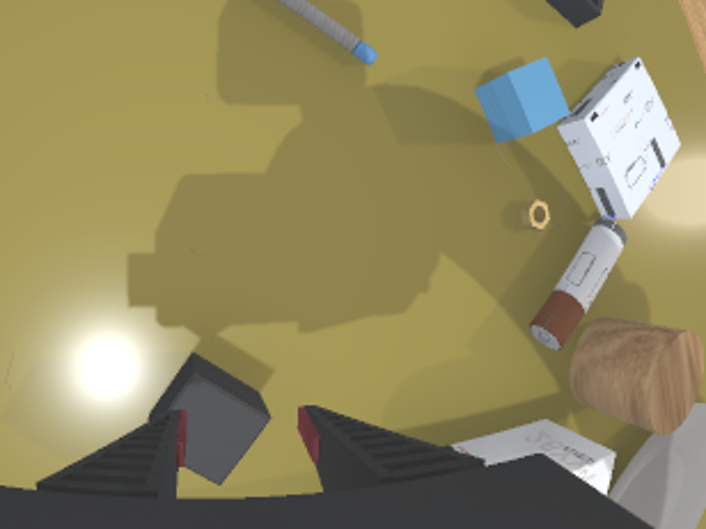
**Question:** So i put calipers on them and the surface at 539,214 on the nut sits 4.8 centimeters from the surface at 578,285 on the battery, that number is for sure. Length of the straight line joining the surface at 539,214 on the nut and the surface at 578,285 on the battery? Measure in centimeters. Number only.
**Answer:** 4.8

